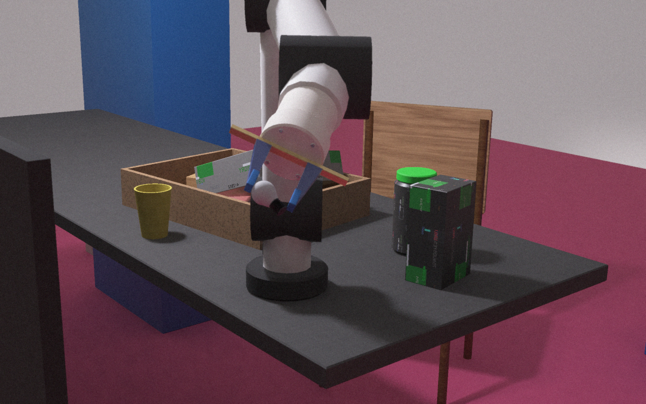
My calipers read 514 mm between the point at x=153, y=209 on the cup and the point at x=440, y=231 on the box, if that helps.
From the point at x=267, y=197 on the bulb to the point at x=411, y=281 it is 547 mm.
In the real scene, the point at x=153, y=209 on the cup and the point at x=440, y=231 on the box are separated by 514 mm, point to point.
